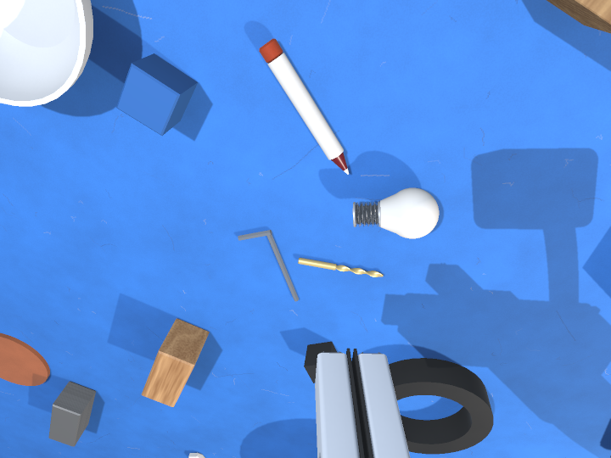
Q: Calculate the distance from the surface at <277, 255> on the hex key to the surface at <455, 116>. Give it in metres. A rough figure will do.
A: 0.15
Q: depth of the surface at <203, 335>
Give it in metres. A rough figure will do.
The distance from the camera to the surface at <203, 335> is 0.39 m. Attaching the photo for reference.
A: 0.39
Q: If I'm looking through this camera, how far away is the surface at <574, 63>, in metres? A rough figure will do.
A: 0.22
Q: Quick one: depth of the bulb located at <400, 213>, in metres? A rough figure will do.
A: 0.26
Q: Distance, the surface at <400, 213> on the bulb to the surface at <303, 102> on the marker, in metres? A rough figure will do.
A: 0.09
